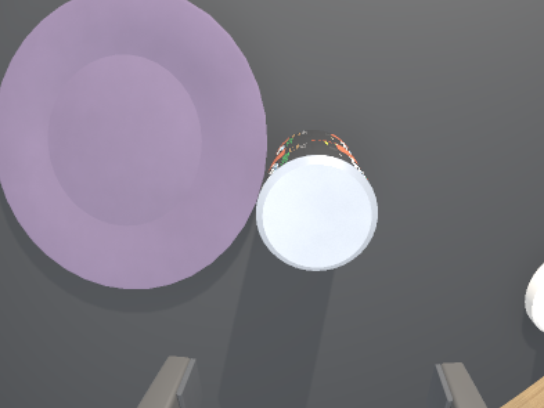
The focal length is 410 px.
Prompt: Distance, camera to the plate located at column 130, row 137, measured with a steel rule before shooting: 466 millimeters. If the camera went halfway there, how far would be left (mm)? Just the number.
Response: 233

